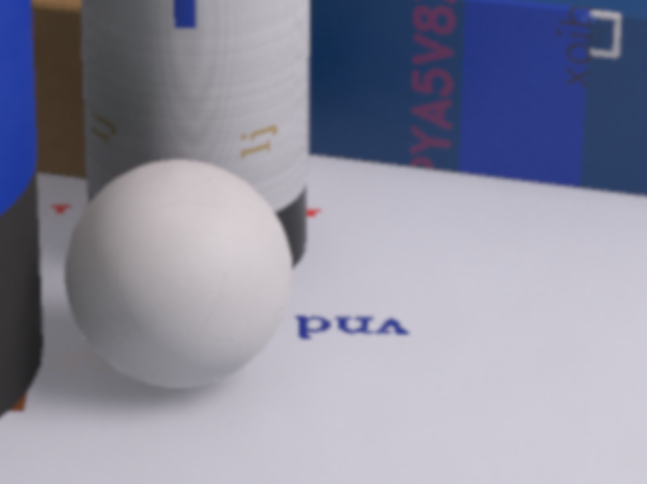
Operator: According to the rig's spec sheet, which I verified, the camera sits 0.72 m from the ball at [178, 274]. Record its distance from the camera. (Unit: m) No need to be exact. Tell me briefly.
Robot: According to the information above, 0.72 m.
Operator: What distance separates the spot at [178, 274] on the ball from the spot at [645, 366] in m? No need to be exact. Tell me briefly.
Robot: It comes to 0.12 m.
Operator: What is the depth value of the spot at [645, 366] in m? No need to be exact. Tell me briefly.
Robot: 0.76 m from the camera.
